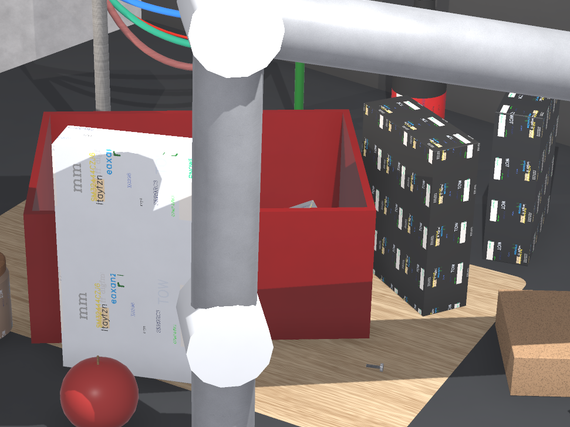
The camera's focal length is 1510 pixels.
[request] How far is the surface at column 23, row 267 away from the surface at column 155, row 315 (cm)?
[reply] approx. 33 cm
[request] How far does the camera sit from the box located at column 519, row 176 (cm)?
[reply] approx. 192 cm
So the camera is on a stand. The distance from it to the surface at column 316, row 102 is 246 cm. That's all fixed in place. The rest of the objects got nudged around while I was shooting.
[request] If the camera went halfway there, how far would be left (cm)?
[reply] 123 cm
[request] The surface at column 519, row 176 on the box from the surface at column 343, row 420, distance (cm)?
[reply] approx. 45 cm
